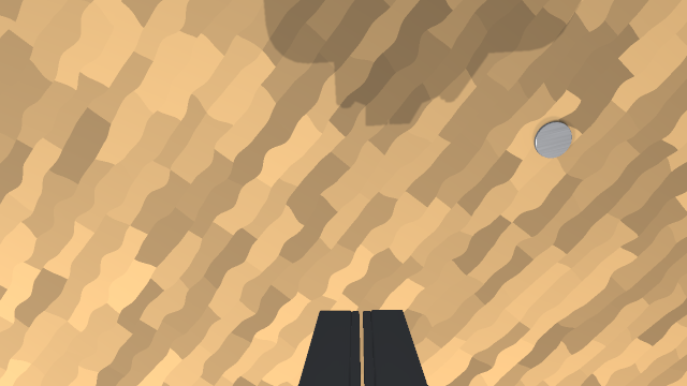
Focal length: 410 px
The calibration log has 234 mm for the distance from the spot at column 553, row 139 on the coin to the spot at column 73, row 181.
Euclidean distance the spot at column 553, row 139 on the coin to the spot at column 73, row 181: 234 mm
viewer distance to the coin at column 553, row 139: 197 mm
